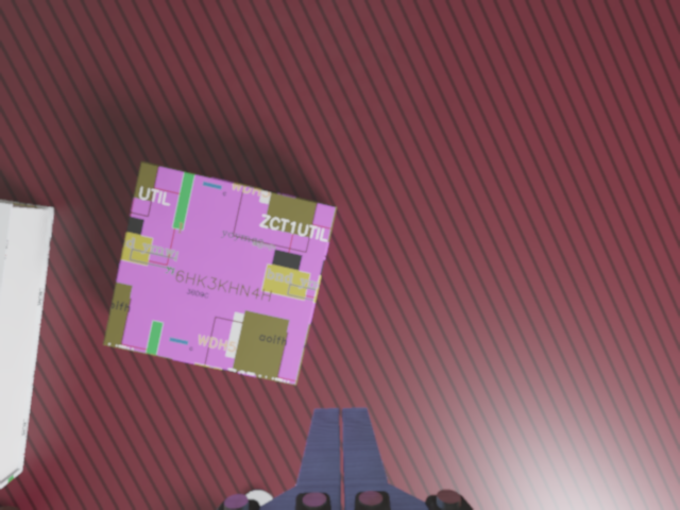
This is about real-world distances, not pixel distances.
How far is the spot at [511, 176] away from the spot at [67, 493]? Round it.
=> I get 31cm.
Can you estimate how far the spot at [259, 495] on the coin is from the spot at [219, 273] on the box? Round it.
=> Looks like 14cm.
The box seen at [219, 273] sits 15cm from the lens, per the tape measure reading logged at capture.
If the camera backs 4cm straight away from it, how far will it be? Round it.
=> That would be 19cm.
